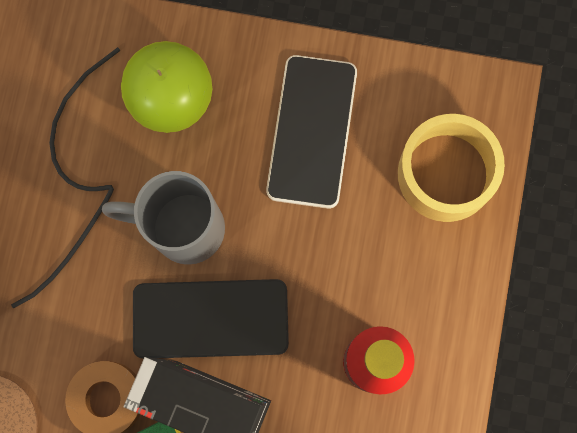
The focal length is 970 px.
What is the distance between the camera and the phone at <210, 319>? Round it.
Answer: 90 cm or so.
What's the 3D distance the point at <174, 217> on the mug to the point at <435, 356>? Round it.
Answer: Around 28 cm, point to point.
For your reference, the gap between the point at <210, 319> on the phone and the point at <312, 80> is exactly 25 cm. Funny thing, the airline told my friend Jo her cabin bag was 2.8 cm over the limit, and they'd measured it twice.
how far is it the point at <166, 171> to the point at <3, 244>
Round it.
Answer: It comes to 17 cm.
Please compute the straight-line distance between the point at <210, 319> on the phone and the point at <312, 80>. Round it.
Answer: 25 cm
